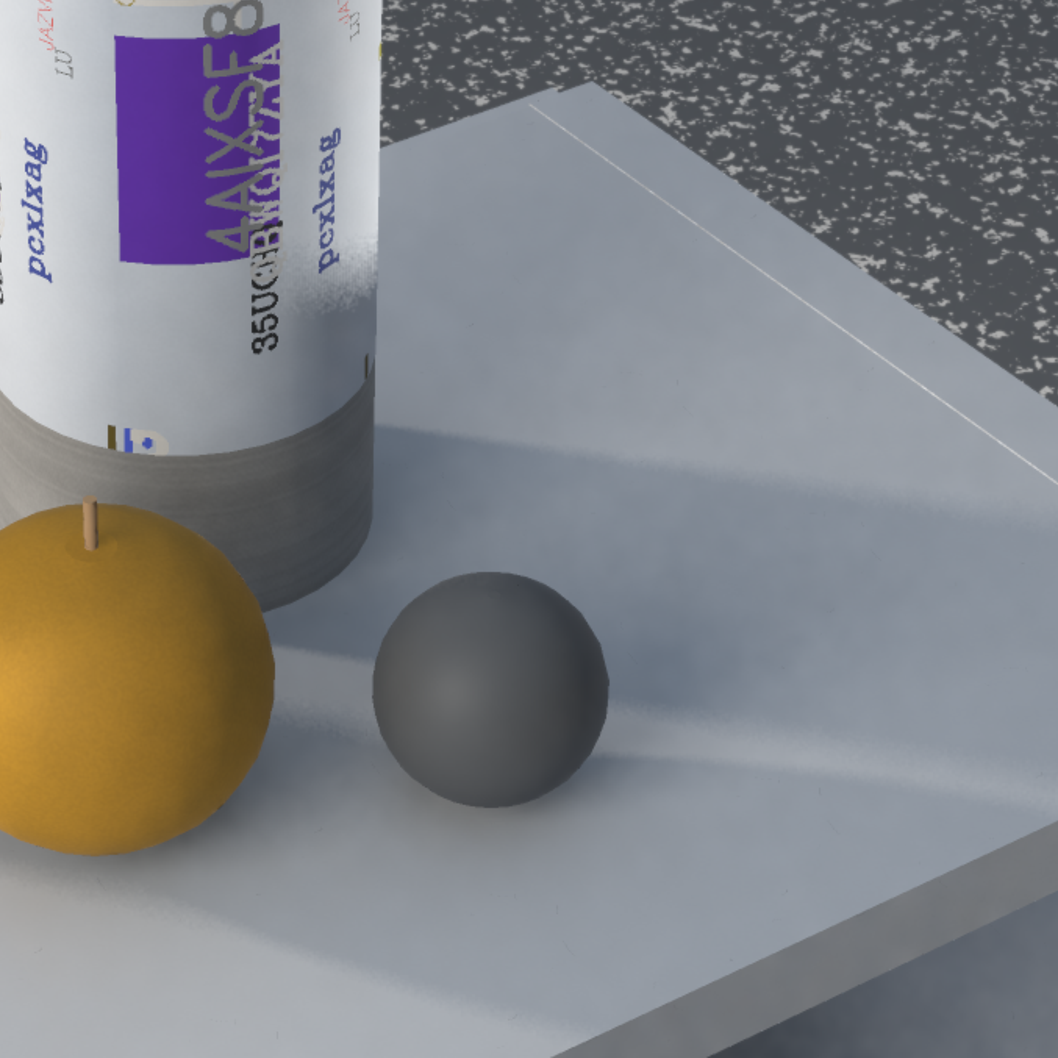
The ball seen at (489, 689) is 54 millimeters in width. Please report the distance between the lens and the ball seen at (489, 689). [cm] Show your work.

Real size ≈ 5.4 cm (your figure)
Edges: (372, 689), (608, 689)
Apparent size = 608 - 372 = 236 px
Focal length ≈ 4350 px
Distance from the camera = focal length * real size / apparent size = 4350 * 5.4 / 236 = 99.5 cm
